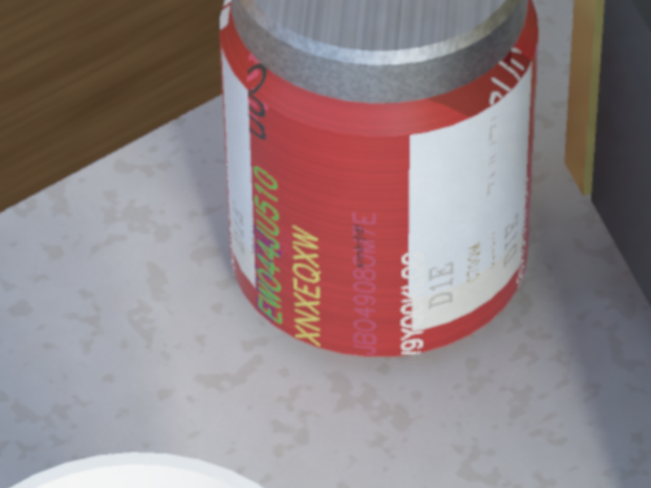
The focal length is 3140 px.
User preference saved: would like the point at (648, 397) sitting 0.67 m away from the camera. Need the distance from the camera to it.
0.715 m
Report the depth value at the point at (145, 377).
0.721 m
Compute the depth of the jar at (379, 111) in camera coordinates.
0.666 m
